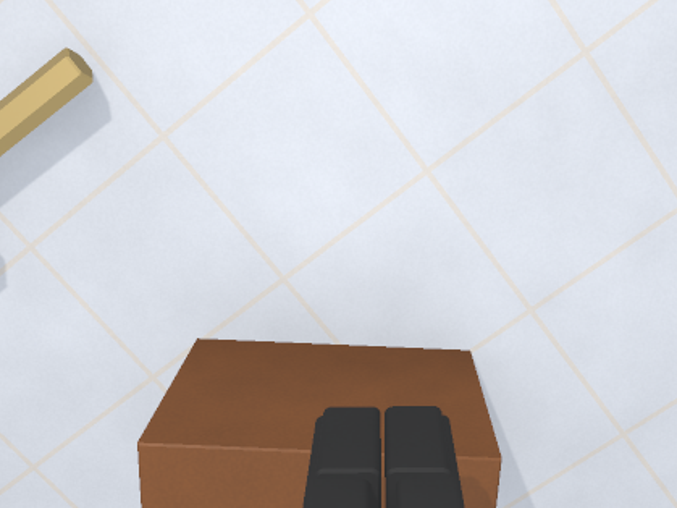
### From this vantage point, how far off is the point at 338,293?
206 millimeters

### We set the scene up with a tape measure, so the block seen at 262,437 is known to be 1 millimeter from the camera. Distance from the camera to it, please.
It looks closer to 160 millimeters, so I'd double-check that 1 millimeter.

